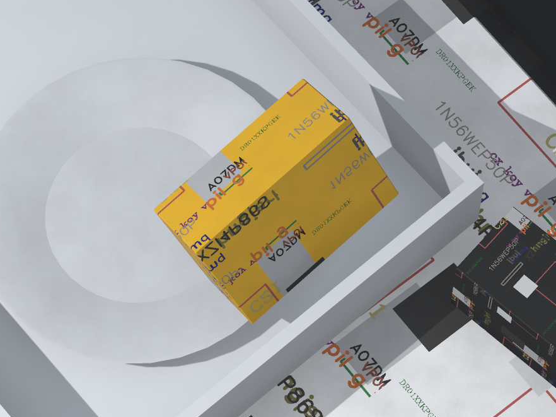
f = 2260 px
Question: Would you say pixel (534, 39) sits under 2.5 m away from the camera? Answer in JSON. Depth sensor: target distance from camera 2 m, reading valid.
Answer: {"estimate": true}

